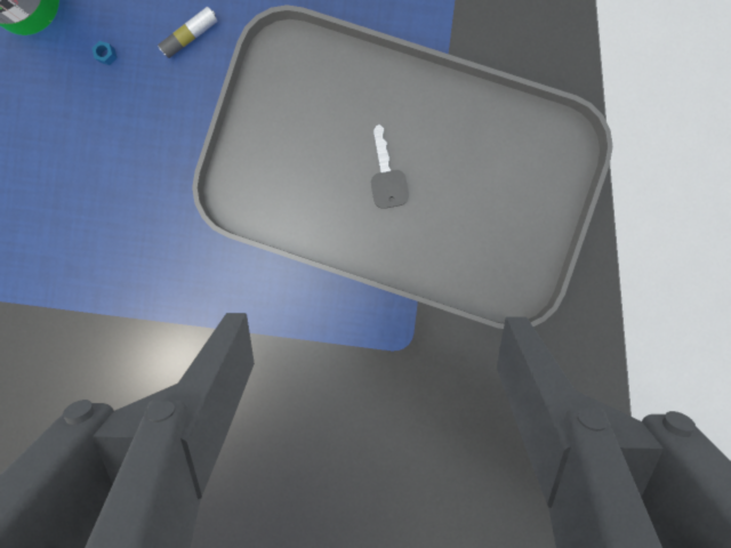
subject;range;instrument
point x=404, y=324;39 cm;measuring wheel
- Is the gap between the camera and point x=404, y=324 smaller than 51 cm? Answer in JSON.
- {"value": true}
